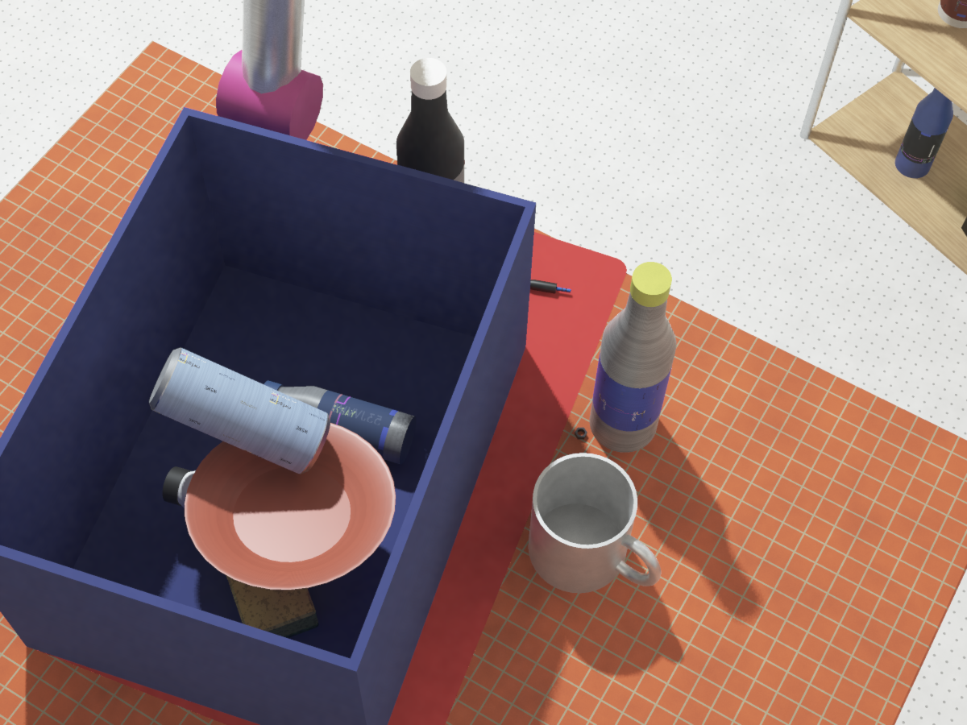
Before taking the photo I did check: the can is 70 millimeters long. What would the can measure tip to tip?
70 millimeters.
